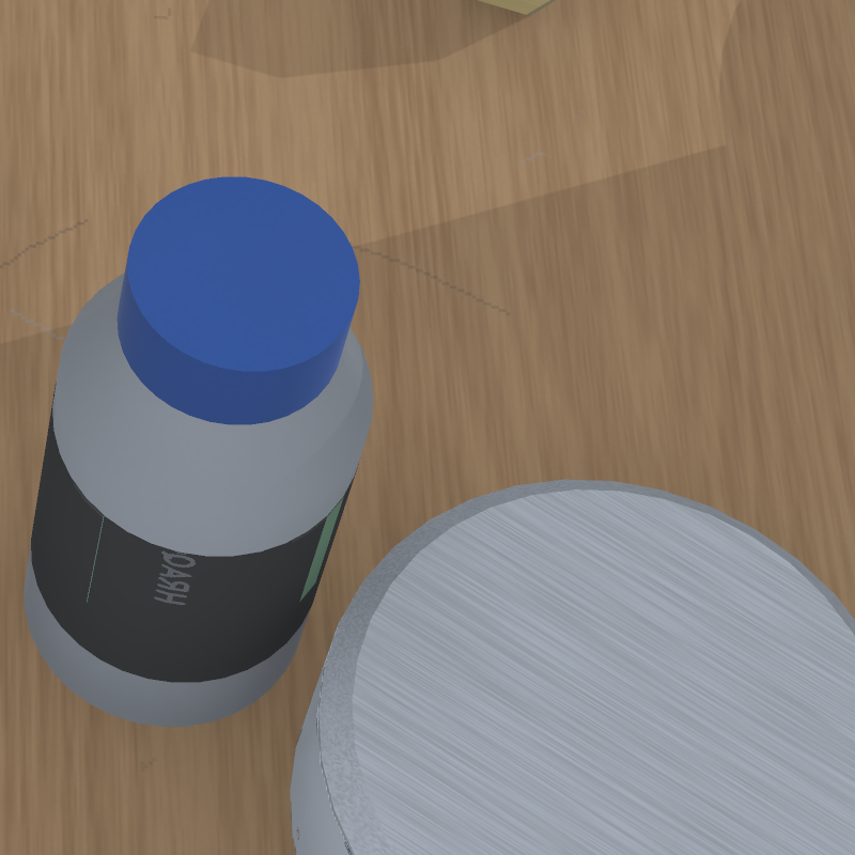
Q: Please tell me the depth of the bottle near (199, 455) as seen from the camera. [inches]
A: Depth: 15.7 inches.
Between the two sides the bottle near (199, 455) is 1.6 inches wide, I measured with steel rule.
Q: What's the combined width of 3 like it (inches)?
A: It works out to 4.8 inches.
